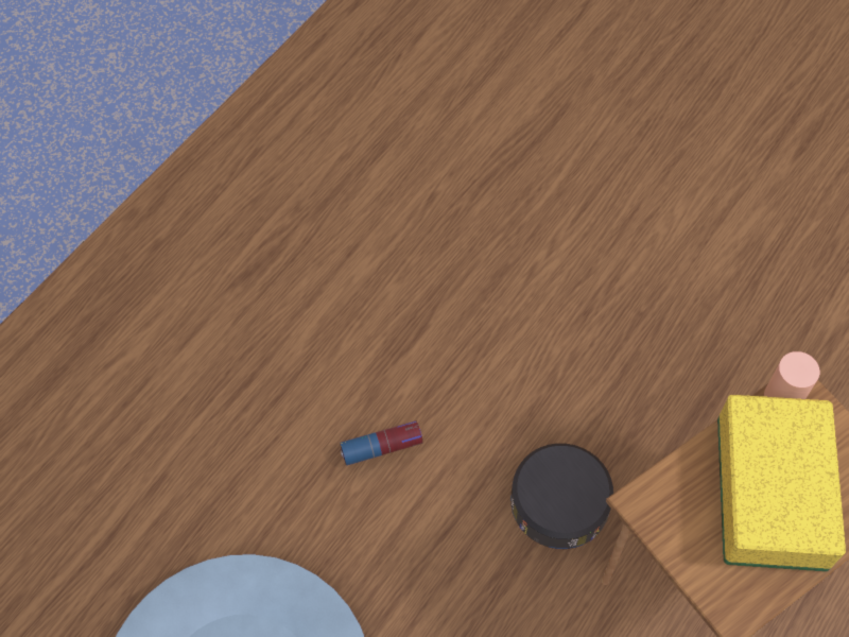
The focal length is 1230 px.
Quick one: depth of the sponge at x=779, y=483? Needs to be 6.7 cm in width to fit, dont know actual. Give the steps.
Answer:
Physical size ≈ 7.6 cm
Endpoints: (721, 485), (838, 480)
Apparent size = √((838 - 721)² + (485 - 480)²) = 117 px
Distance from the camera = focal length · physical size / apparent size = 1230 · 7.6 / 117 = 79.9 cm
